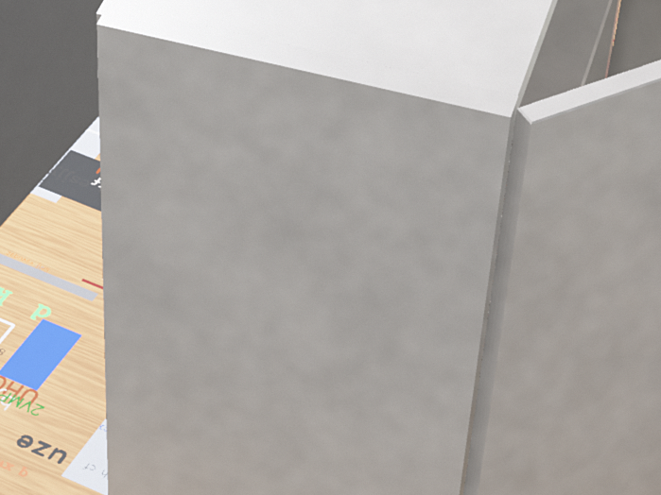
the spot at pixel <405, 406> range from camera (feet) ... 4.6
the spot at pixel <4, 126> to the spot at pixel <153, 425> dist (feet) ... 2.8
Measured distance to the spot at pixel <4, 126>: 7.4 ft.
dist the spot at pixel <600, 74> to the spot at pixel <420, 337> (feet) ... 1.7
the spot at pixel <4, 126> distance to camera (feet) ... 7.4
